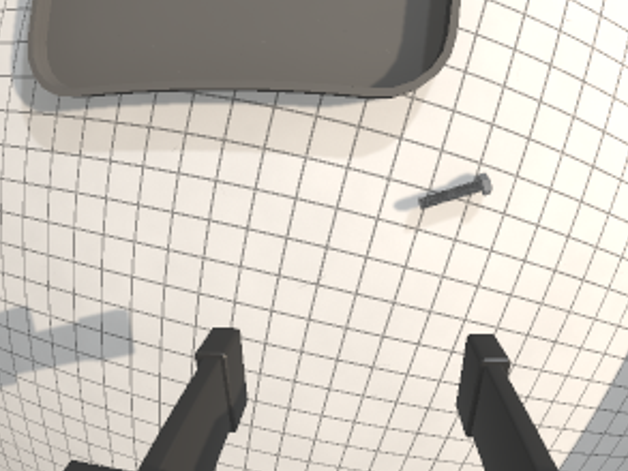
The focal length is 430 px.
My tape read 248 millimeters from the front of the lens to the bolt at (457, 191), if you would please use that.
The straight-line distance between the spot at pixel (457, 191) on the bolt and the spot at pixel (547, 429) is 223 millimeters.
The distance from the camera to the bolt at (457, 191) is 248 millimeters.
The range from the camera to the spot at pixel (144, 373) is 308 millimeters.
